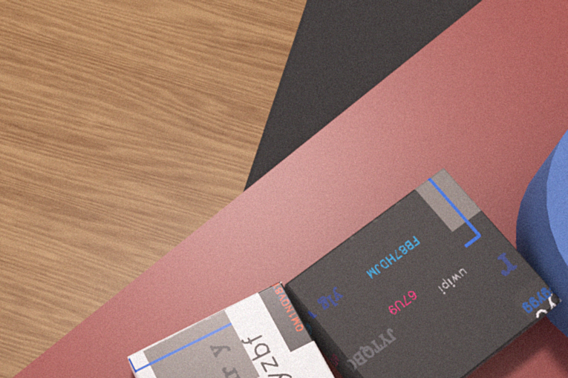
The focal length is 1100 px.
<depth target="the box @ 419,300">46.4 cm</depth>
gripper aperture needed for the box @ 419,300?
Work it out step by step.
Distance from the camera = 46.4 cm (your figure)
Edge pixels: (333, 364), (500, 232)
Apparent size = sqrt((500 - 333)^2 + (364 - 232)^2) = 213 px
True size = distance from the camera * apparent size / focal length = 46.4 * 213 / 1100 = 9.0 cm
